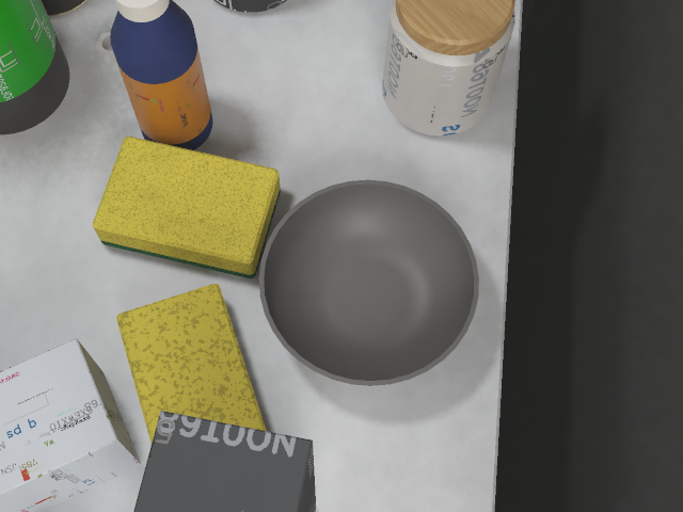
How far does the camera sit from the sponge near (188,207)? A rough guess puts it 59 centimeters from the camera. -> about 62.5 centimeters
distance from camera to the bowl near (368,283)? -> about 63.4 centimeters
